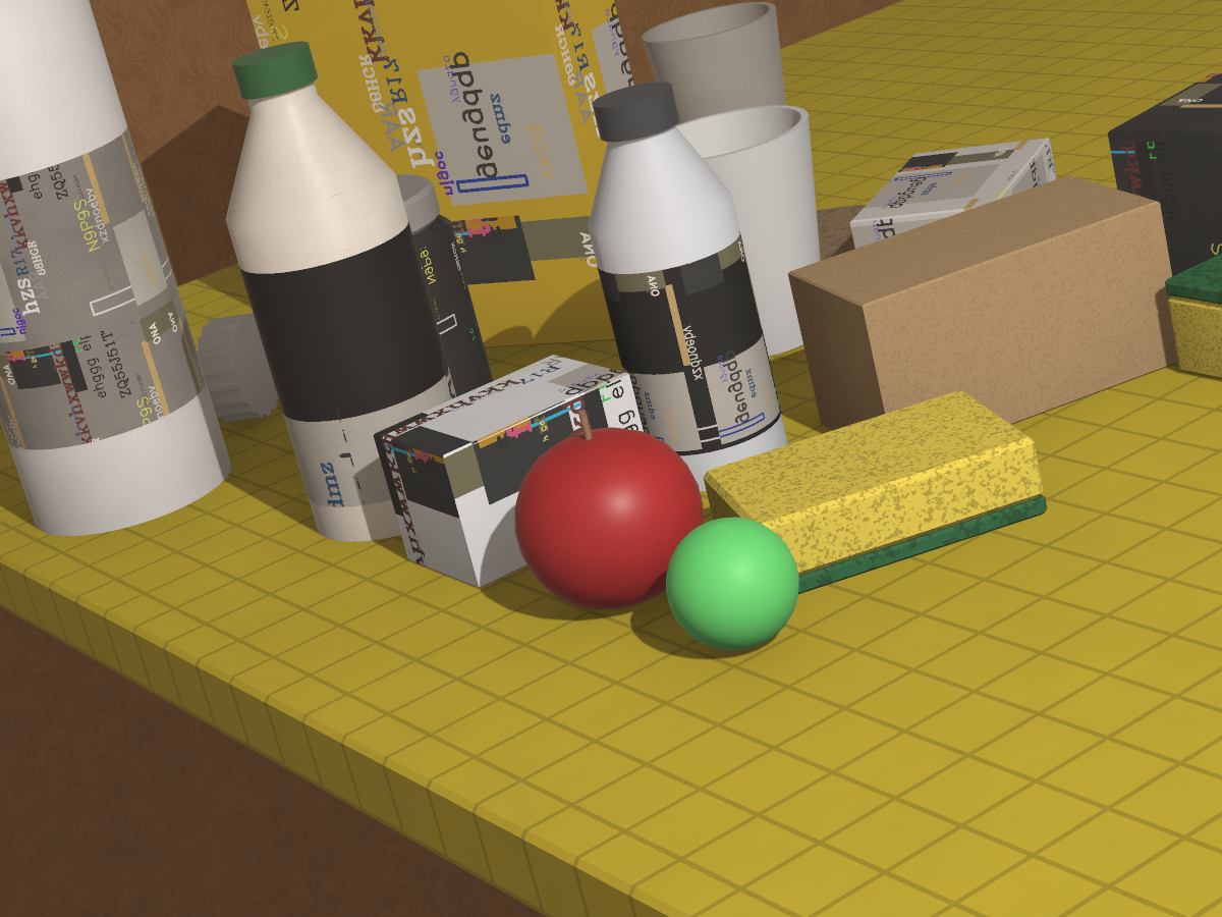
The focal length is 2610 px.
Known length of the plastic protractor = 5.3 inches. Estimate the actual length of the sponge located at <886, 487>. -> 3.8 inches
